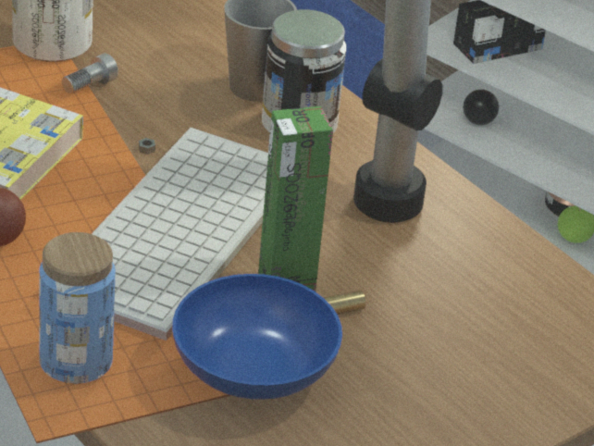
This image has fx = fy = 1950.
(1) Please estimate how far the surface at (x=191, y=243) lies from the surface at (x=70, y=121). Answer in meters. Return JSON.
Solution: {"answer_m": 0.2}
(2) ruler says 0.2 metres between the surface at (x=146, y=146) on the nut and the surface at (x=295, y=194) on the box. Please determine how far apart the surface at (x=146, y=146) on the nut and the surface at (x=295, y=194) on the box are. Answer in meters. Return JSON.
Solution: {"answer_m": 0.2}
